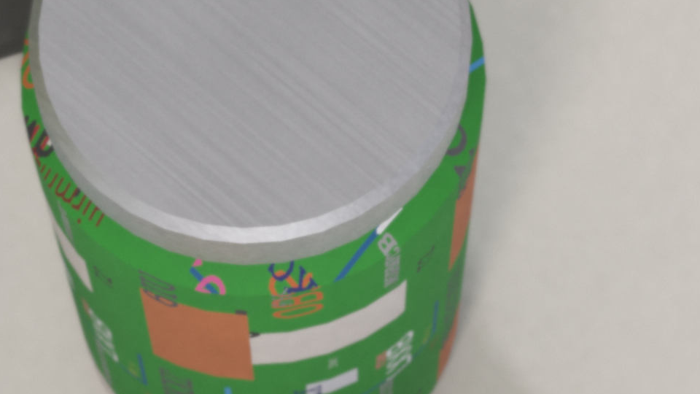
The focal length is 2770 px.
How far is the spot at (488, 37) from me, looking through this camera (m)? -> The camera depth at the spot at (488, 37) is 0.641 meters.
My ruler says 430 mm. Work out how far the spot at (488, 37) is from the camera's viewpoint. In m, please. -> The distance between the lens and the spot at (488, 37) is 0.43 meters.
